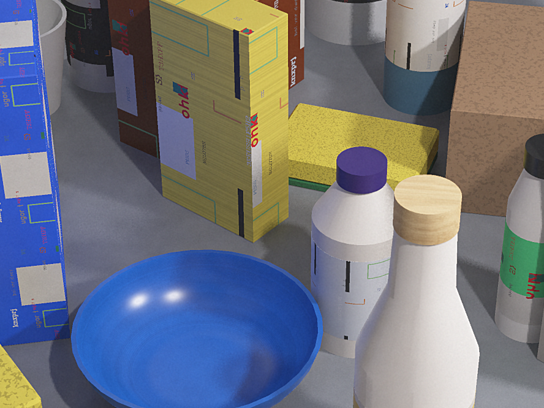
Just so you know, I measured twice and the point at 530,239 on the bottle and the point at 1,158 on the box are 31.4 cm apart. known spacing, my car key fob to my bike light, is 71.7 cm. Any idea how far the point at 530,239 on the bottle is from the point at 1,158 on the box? That's given as 31.4 cm.
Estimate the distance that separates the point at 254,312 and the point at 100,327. I get 9.8 cm.
